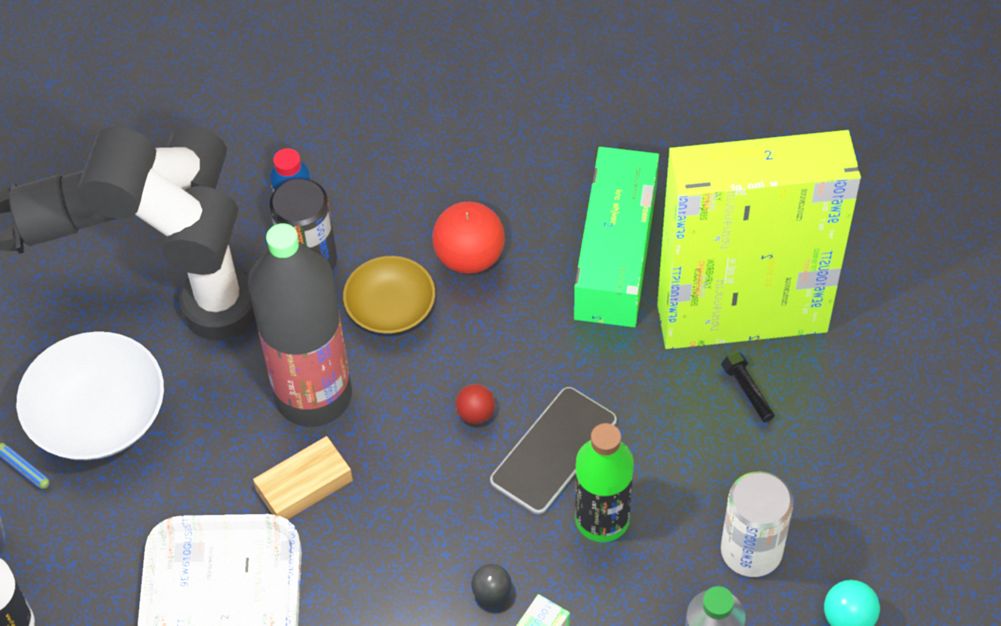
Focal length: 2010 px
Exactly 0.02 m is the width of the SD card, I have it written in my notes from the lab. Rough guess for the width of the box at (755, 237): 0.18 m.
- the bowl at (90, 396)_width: 0.16 m
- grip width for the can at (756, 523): 0.06 m
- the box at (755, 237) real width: 0.2 m
